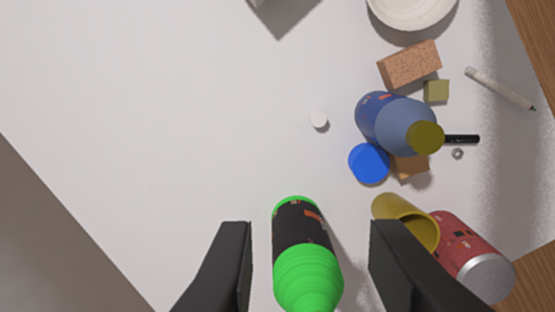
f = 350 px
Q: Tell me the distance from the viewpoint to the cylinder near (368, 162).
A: approximately 444 millimetres
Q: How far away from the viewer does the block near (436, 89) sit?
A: approximately 433 millimetres
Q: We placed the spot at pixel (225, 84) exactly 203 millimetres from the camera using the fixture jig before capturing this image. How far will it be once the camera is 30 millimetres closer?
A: 173 millimetres
